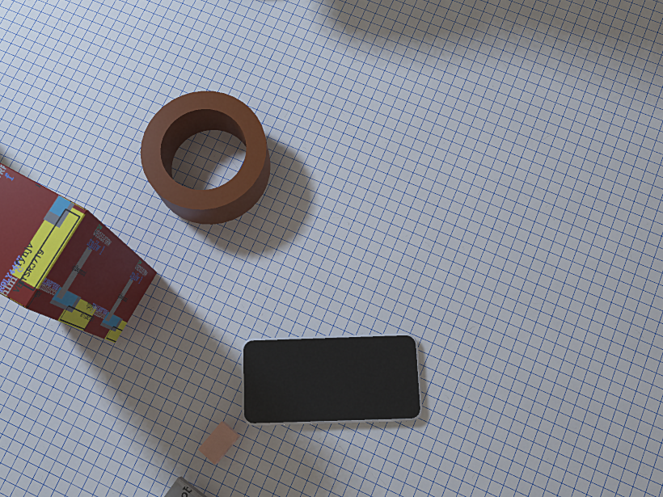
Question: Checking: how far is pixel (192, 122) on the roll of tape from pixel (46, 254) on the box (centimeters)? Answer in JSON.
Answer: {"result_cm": 24.7}

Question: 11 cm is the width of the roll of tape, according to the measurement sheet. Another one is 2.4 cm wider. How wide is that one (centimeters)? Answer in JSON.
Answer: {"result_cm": 13.4}

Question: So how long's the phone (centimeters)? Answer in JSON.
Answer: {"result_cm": 15.3}

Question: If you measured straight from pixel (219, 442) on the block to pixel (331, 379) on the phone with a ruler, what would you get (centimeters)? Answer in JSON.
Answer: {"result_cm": 10.8}

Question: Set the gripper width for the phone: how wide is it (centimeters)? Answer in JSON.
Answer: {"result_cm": 7.4}

